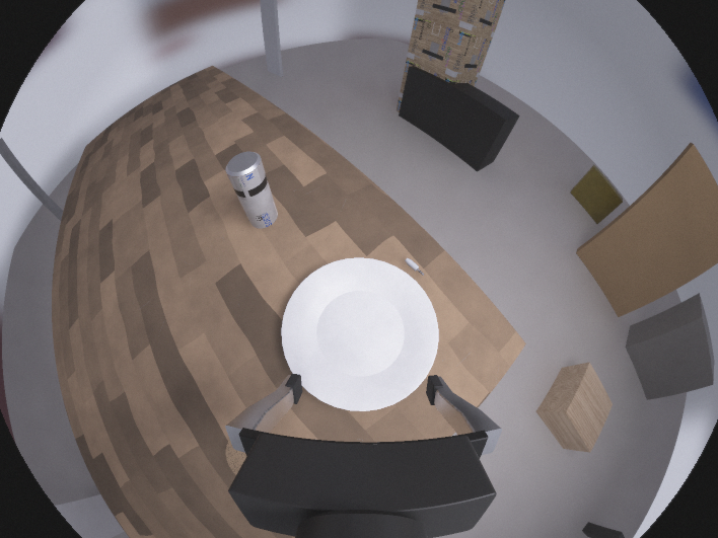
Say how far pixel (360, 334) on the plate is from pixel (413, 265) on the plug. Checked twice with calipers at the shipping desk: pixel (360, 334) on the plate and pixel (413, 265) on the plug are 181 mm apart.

181 mm.

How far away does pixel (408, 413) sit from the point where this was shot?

Roughly 381 mm.

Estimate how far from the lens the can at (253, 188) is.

Roughly 407 mm.

